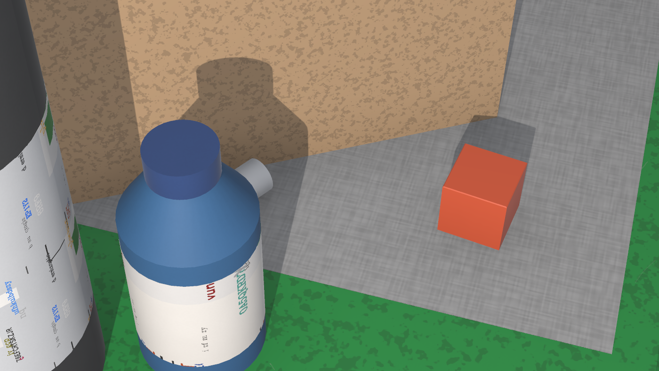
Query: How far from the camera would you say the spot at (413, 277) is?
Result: Maybe 548 millimeters.
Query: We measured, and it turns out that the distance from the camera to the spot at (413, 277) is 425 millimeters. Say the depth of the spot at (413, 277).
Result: Based on your figure, 425 millimeters.
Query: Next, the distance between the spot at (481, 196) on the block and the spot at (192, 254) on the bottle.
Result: I get 123 millimeters.
